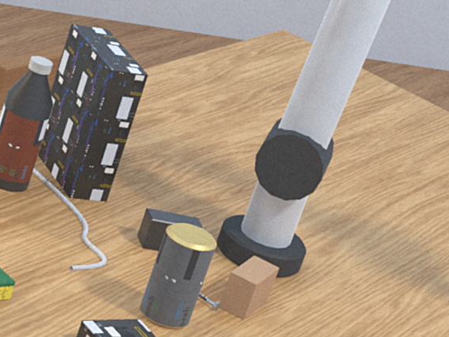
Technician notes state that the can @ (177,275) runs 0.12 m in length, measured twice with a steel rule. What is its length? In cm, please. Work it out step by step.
True size = 12.0 cm (your figure)
Answer: 12.0 cm
